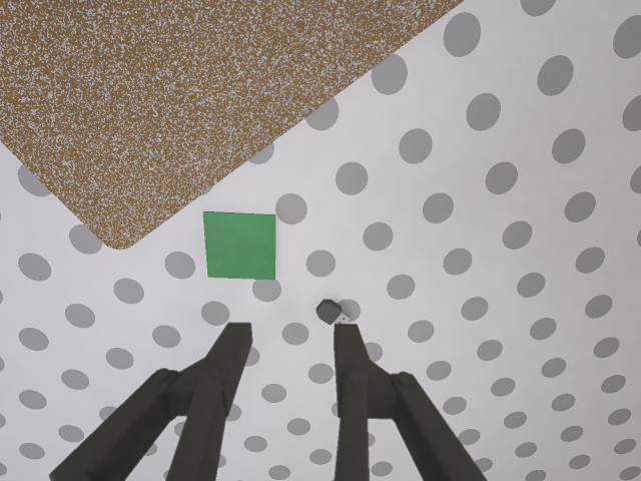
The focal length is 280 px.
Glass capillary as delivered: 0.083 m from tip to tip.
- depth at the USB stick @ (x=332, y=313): 0.242 m.
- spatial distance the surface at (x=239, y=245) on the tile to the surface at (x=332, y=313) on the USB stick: 0.097 m.
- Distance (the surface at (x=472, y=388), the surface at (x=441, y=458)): 0.277 m.
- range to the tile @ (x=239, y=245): 0.226 m.
